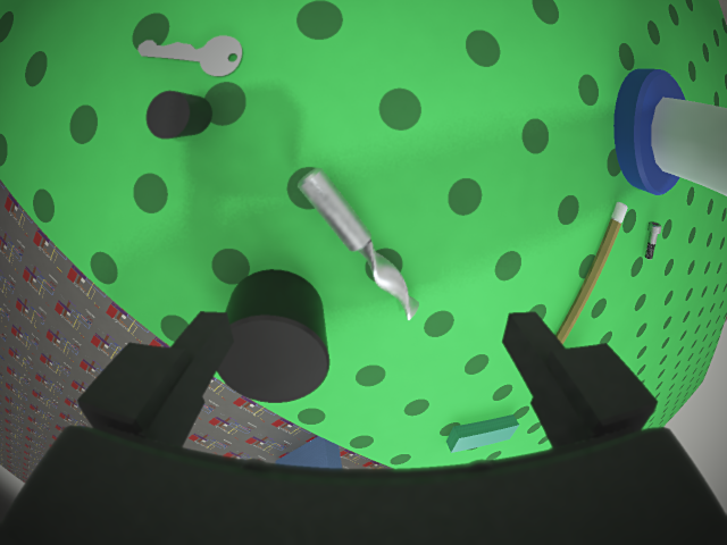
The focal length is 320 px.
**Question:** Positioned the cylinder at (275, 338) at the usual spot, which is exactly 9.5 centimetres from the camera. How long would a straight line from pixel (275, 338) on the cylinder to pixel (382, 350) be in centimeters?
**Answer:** Straight line: 6.7 centimetres.

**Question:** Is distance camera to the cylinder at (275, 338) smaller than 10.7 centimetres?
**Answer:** yep

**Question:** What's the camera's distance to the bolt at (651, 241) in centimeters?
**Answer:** 14.8 centimetres from the camera.

